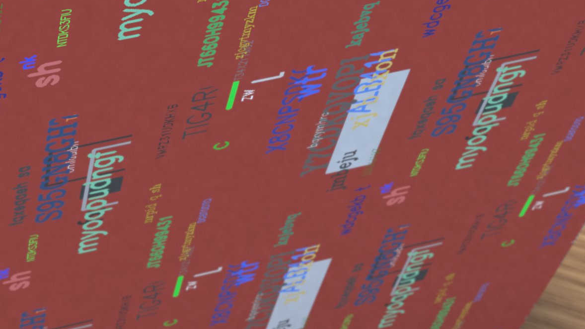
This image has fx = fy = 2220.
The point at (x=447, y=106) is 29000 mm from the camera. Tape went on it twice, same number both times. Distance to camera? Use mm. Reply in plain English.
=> Roughly 515 mm. The 29000 mm figure must have the wrong number or unit.
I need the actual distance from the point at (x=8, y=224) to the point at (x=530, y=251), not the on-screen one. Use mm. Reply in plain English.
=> It's about 178 mm.
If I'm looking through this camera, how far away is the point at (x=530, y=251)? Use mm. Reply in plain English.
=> Roughly 617 mm.
